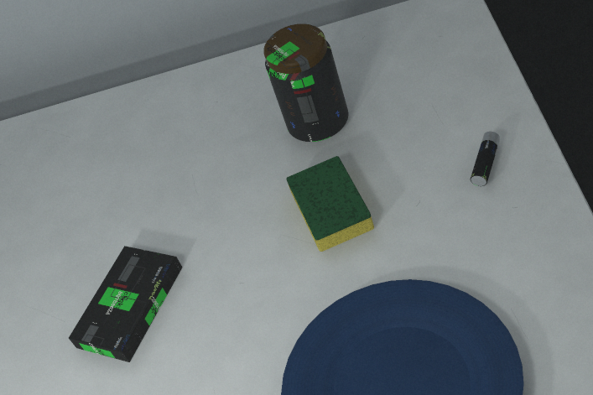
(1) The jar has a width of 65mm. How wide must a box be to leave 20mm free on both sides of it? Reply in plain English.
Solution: It works out to 105mm.
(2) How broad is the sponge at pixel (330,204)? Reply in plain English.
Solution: The width of the sponge at pixel (330,204) is 57mm.
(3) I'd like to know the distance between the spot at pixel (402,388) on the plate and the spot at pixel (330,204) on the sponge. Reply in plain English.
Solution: The direct distance between the spot at pixel (402,388) on the plate and the spot at pixel (330,204) on the sponge works out to 199mm.
